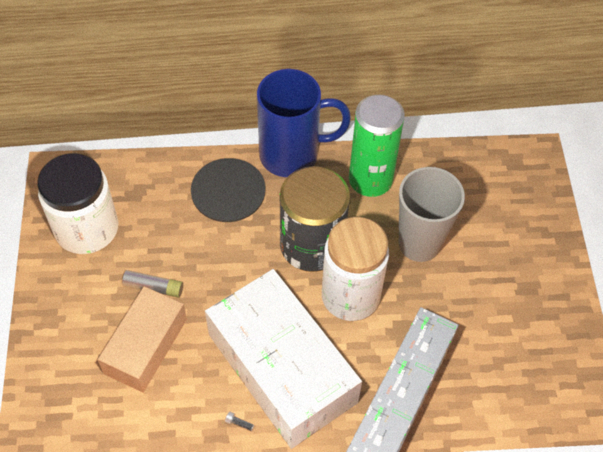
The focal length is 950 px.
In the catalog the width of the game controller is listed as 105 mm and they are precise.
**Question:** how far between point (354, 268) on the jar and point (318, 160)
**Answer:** 248 mm

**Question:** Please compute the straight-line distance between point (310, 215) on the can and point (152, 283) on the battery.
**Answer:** 197 mm

